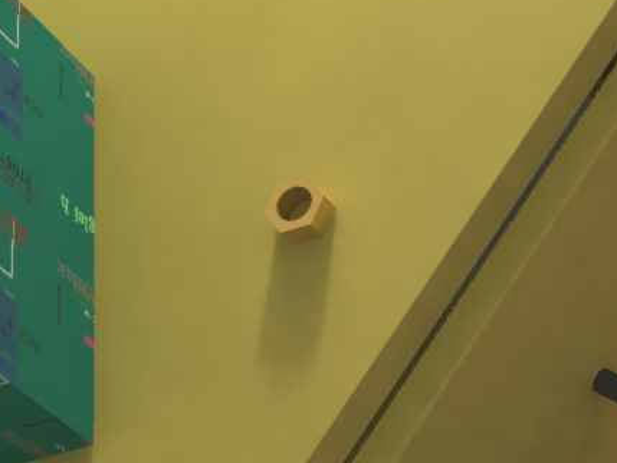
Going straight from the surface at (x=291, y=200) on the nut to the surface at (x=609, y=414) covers 13 cm.
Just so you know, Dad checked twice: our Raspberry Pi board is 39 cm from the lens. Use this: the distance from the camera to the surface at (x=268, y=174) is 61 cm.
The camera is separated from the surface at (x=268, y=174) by 61 cm.
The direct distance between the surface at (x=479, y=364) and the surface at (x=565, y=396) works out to 5 cm.
